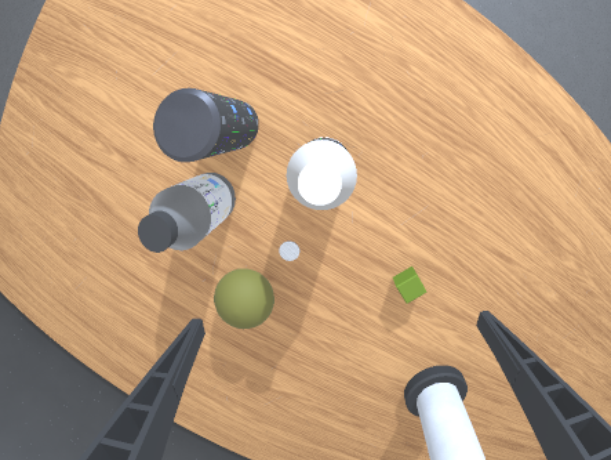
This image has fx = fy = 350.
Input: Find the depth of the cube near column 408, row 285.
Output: Approx. 35.9 cm
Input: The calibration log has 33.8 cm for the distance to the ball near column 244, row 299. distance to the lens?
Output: 33.8 cm
